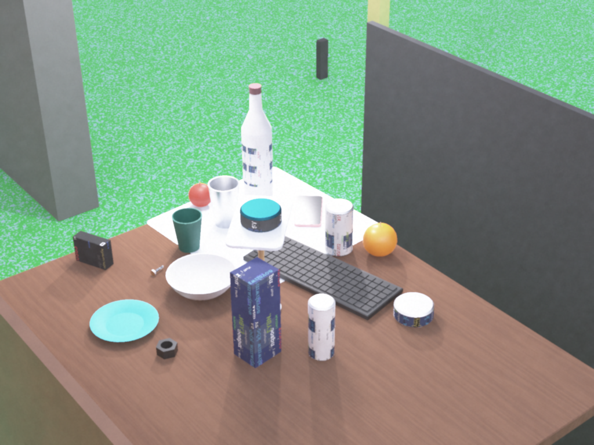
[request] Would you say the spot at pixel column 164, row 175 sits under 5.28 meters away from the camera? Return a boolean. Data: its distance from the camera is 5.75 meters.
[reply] false
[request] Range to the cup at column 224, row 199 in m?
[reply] 3.11 meters
